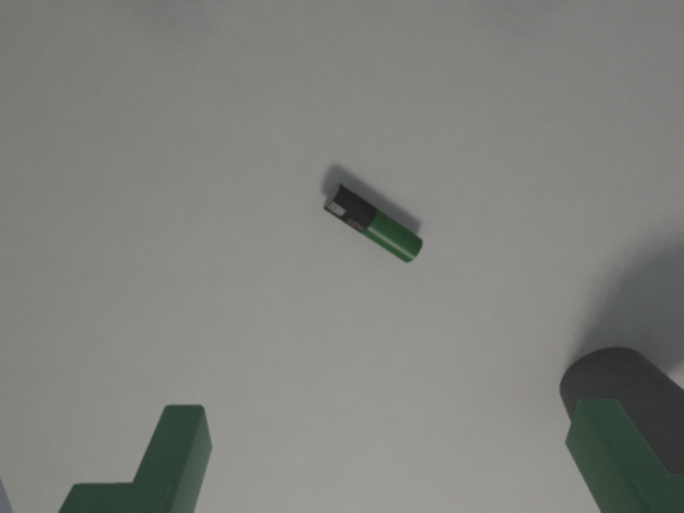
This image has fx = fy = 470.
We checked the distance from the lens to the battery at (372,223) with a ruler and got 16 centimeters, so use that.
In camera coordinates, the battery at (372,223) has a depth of 16 centimeters.
